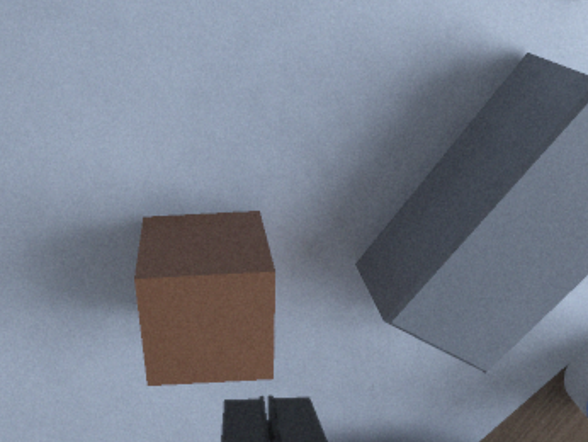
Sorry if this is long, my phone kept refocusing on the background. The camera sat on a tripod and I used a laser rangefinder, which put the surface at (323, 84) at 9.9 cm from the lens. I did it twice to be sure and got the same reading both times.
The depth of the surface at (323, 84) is 9.9 cm.
